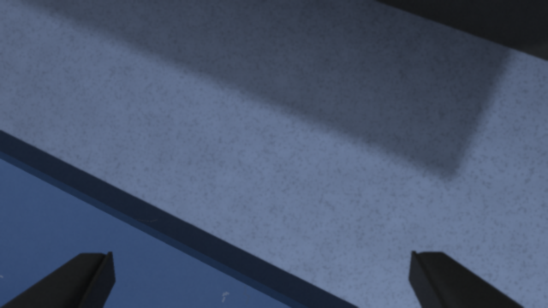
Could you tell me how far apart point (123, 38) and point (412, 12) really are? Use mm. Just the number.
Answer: 664
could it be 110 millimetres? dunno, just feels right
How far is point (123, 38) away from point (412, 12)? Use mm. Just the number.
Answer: 664
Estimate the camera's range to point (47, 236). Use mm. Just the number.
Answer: 188
